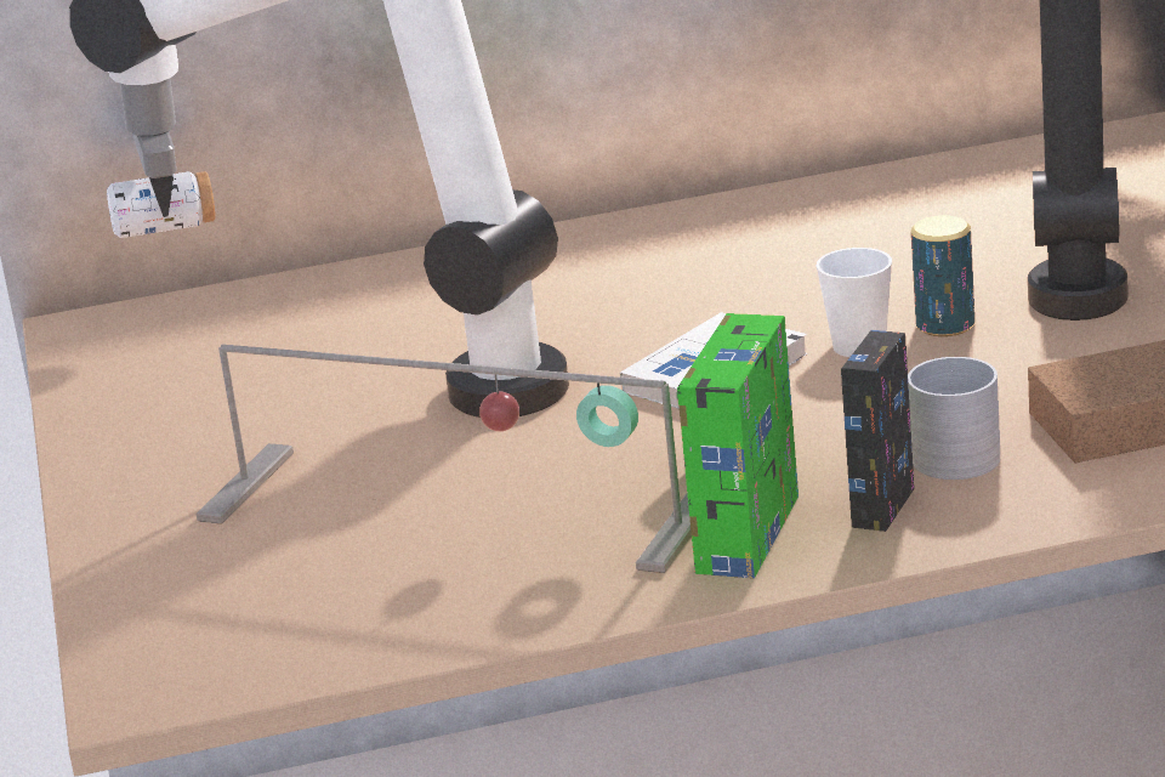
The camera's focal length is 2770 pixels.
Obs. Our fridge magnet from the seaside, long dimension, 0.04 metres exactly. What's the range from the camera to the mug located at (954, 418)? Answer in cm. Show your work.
Actual size ≈ 13.1 cm
Opposite edges: (951, 357), (958, 479)
Size in the image = √((958 - 951)² + (479 - 357)²) = 122 px
Distance from the camera = focal length × actual size / size in the image = 2770 × 13.1 / 122 = 297.4 cm
